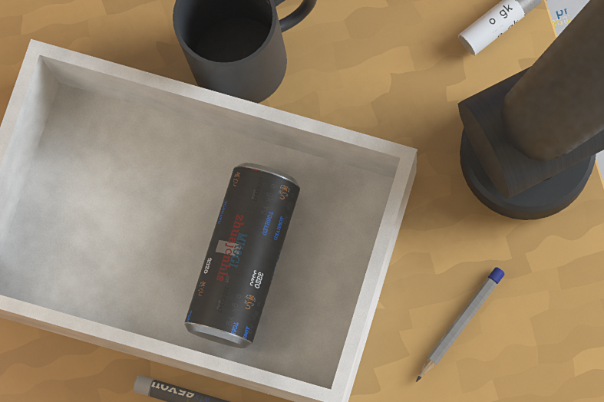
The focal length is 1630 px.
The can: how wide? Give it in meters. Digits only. 0.05
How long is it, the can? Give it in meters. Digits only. 0.14
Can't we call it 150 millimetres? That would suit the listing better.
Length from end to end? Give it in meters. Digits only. 0.14
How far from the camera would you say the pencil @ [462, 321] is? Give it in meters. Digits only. 1.26
